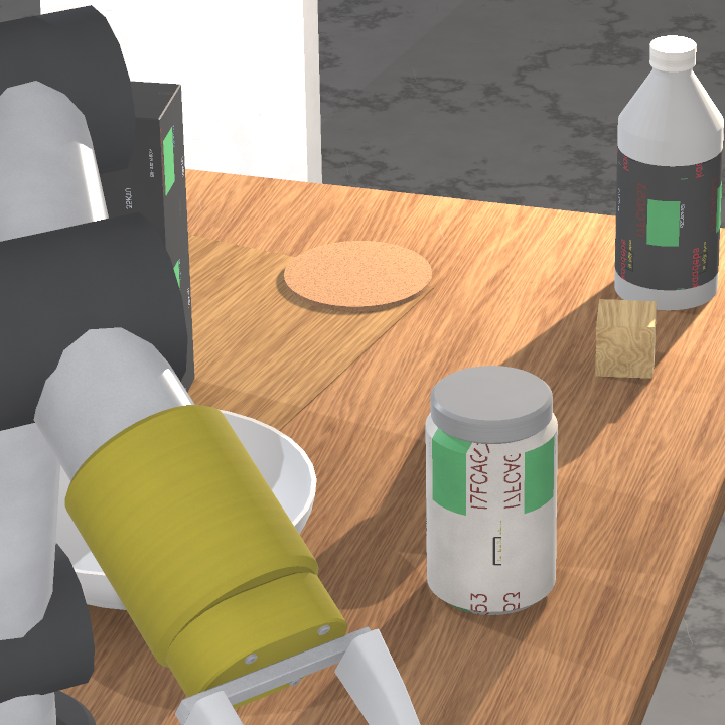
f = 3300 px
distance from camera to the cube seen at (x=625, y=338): 2.11 metres
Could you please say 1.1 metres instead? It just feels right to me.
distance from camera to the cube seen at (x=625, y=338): 2.11 metres
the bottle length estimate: 0.18 metres
